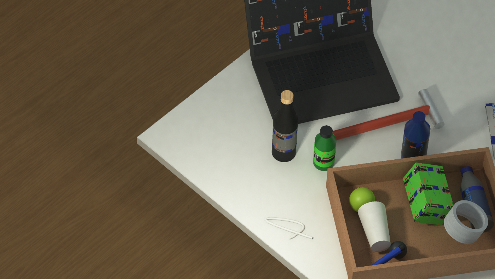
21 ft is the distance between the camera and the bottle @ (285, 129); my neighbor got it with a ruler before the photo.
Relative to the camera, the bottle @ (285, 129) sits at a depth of 21 ft.
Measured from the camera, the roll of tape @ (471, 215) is 21 ft away.
